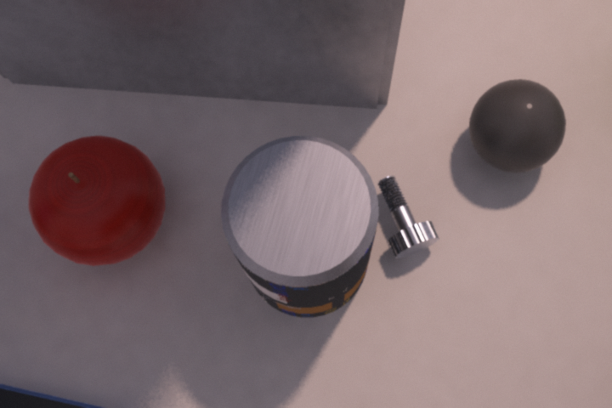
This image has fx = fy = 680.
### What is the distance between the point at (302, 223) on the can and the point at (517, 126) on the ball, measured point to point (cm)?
Around 15.1 cm

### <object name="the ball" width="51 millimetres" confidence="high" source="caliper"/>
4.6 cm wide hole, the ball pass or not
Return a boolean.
False

